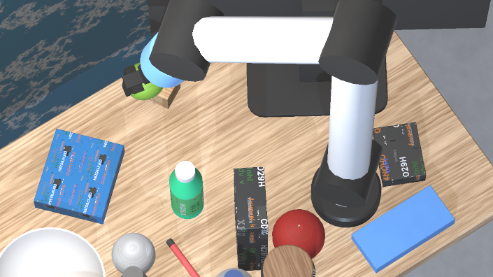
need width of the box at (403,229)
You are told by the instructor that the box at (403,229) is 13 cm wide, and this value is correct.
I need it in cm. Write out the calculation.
True span = 13.0 cm, as given
Answer: 13.0 cm
